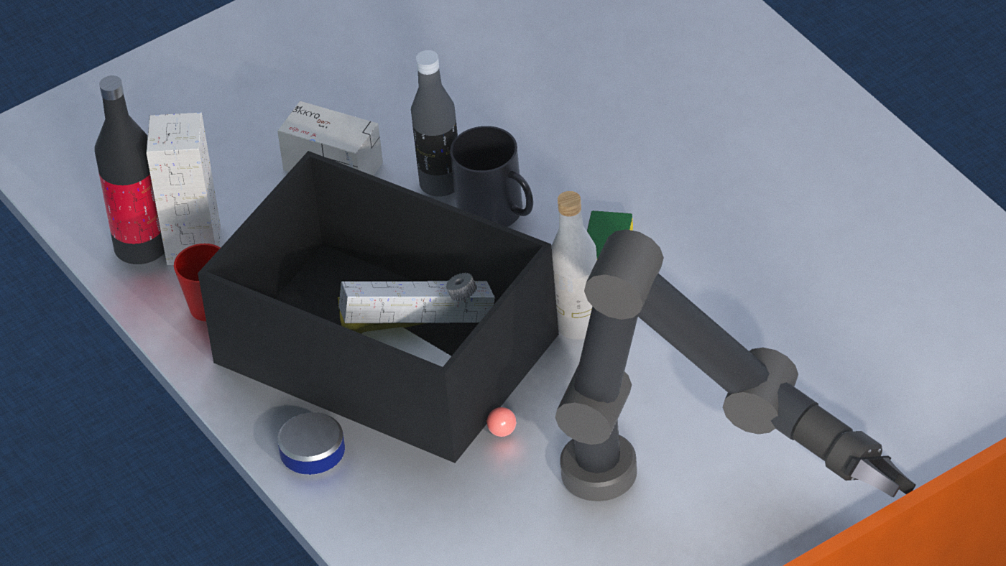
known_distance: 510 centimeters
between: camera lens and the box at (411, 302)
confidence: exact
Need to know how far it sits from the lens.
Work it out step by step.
Depth = 510.0 cm (from the question)
No estimate is needed, so the answer is 510.0 cm.
